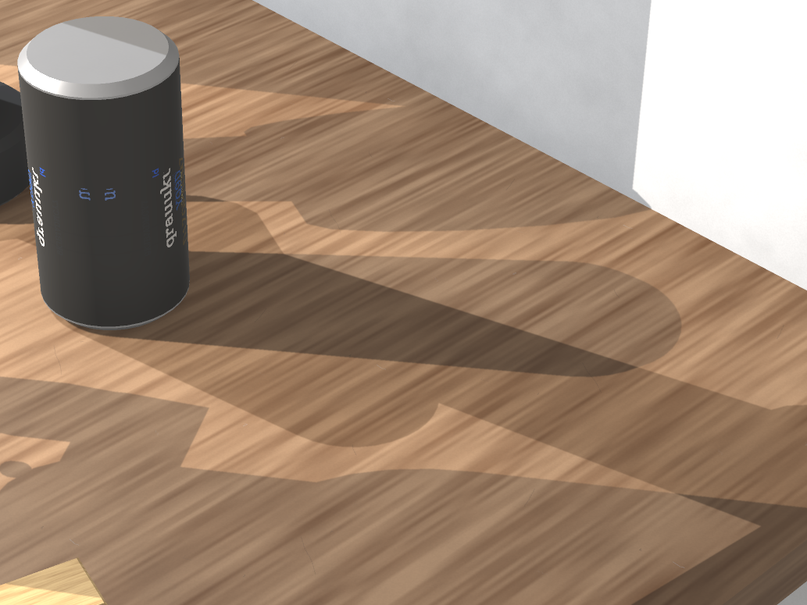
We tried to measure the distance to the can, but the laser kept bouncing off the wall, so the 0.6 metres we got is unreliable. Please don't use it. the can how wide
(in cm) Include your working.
Distance from the camera ≈ 78.4 cm
Endpoints: (29, 180), (183, 165)
Size in pixels = √((183 − 29)² + (180 − 165)²) = 155 px
Focal length ≈ 1880 px
Real size = distance from the camera × size in pixels ÷ focal length = 78.4 × 155 ÷ 1880 = 6.5 cm
